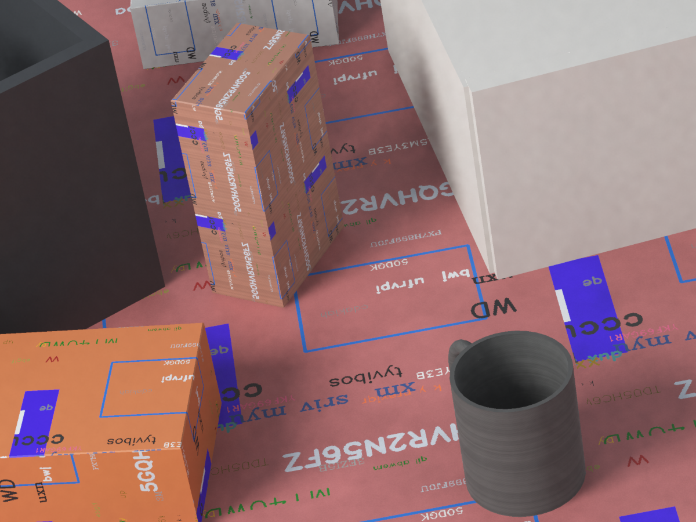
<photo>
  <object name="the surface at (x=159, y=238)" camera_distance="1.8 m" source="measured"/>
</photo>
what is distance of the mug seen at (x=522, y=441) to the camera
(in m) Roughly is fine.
It's 1.5 m away.
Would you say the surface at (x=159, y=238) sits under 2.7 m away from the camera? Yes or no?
yes
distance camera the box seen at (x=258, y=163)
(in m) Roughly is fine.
1.7 m from the camera.
